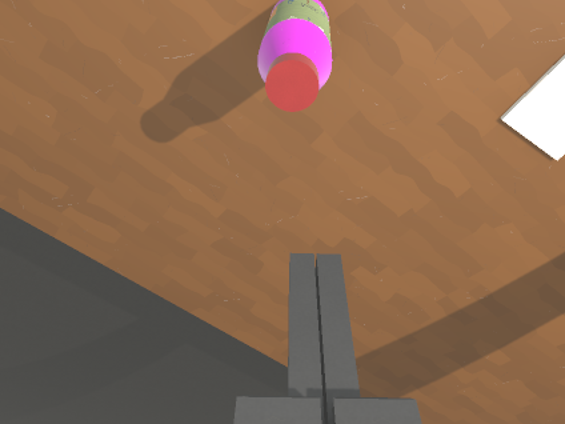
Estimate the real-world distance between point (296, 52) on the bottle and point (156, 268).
about 35.2 cm

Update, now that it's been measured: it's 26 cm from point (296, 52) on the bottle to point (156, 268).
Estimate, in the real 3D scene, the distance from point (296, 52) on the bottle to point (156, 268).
26 cm

